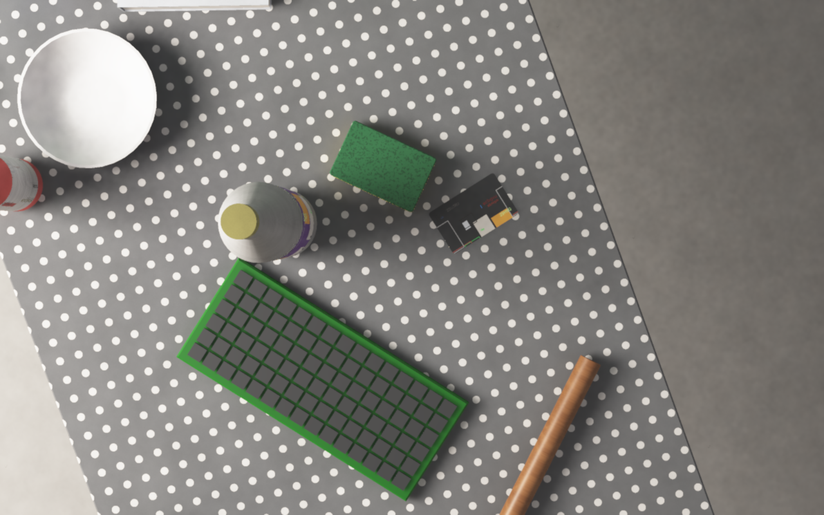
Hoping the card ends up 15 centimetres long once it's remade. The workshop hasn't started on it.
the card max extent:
8.4 centimetres
